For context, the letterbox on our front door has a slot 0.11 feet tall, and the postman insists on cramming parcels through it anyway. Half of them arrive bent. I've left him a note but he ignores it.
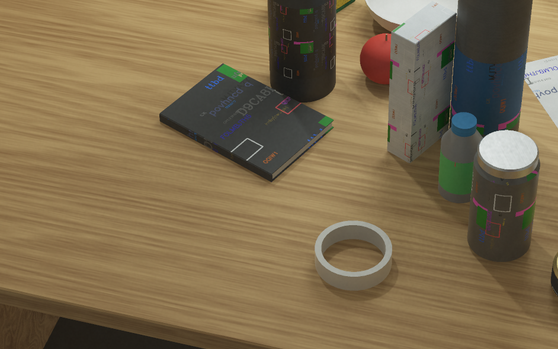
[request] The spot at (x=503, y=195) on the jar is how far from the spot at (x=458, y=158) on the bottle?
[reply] 0.4 feet
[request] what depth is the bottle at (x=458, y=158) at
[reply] 6.4 feet
